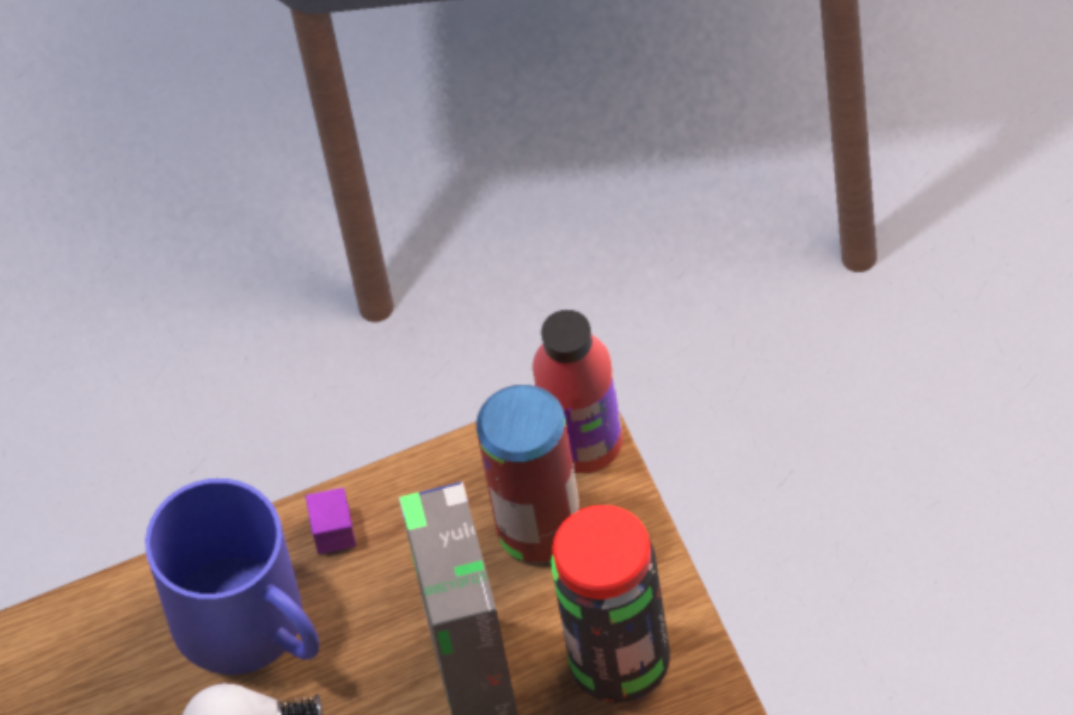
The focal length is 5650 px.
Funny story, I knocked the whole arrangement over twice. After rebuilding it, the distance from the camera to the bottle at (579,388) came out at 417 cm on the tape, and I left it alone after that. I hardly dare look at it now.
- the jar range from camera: 404 cm.
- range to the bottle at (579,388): 417 cm.
